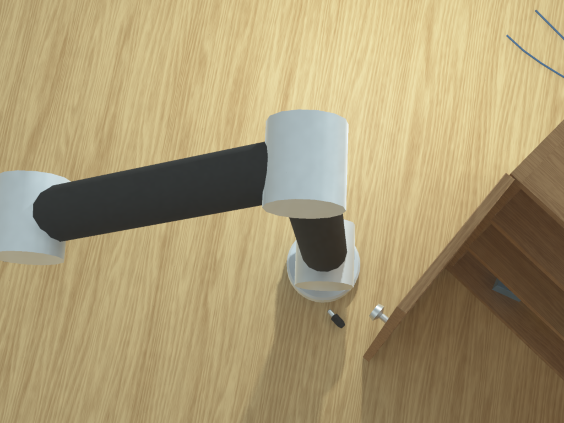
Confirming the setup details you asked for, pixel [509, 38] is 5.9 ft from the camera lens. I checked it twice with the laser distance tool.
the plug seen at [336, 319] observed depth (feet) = 5.5
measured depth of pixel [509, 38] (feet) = 5.9
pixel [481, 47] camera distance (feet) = 5.9
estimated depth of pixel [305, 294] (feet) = 5.5
